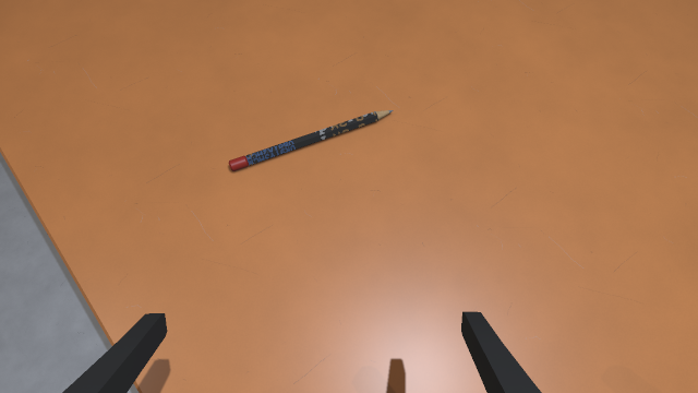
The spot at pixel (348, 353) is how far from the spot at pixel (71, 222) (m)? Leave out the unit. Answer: 0.18
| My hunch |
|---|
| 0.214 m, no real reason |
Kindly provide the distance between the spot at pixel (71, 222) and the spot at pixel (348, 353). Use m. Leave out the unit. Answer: 0.18
